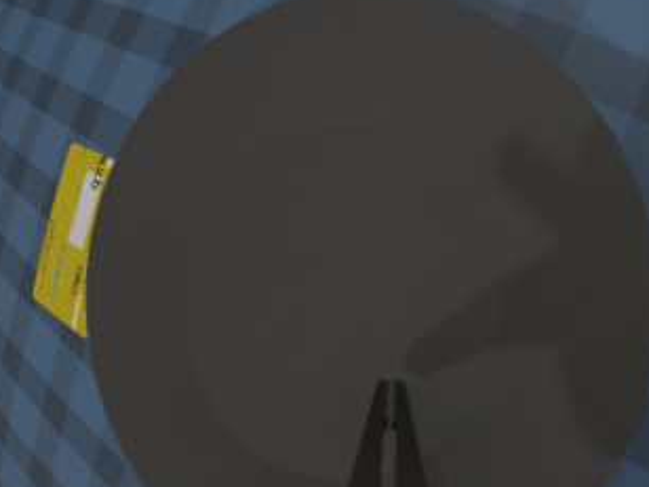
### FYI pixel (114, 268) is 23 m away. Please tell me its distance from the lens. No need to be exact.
About 23 centimetres, going by the photo. Is 23 m a typo?

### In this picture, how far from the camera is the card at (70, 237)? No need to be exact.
It's roughly 27 centimetres from the lens.

